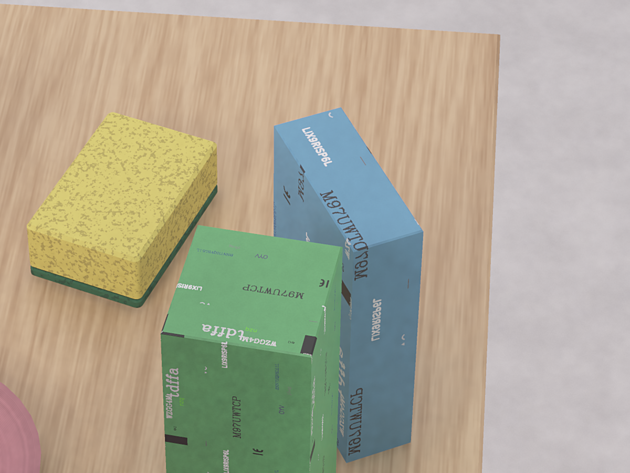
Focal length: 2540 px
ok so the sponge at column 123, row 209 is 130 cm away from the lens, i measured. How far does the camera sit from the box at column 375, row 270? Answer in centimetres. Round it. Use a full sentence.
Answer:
In camera coordinates, the box at column 375, row 270 has a depth of 114 cm.
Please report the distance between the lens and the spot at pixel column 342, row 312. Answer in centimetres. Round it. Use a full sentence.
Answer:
Measured from the camera, the spot at pixel column 342, row 312 is 117 cm away.
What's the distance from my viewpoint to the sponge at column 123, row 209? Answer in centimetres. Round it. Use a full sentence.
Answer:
The distance from the camera to the sponge at column 123, row 209 is 130 cm.
